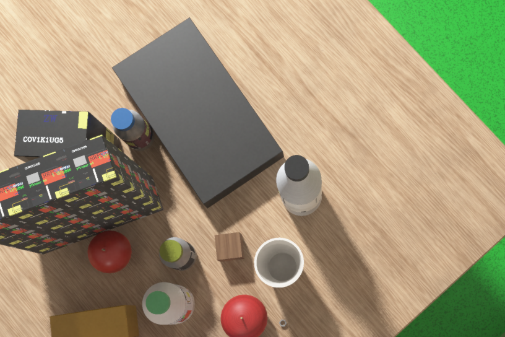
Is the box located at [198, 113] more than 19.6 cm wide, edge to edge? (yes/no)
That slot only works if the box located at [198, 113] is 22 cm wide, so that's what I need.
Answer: No
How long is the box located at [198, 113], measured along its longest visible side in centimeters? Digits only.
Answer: 25.4
